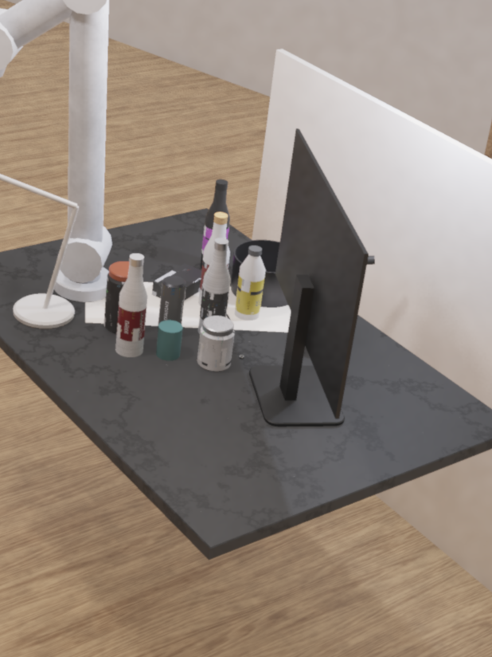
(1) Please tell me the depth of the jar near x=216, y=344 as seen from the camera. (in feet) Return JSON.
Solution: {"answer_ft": 9.2}
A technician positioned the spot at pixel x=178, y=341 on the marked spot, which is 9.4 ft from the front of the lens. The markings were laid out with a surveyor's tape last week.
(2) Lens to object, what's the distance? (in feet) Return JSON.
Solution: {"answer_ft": 9.4}
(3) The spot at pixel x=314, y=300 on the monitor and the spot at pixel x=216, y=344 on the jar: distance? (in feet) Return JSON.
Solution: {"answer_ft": 0.9}
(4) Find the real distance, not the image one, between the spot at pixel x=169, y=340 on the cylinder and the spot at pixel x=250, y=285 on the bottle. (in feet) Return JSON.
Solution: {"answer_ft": 0.9}
